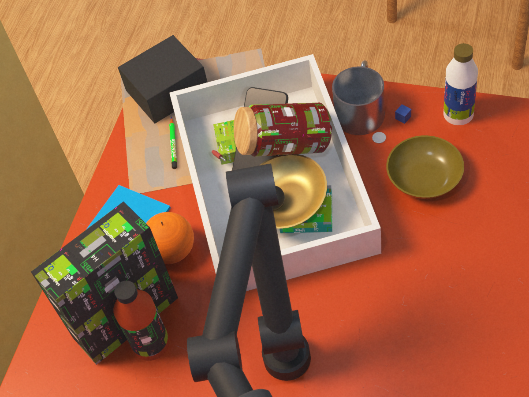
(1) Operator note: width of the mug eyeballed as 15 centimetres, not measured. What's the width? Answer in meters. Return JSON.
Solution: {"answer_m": 0.08}
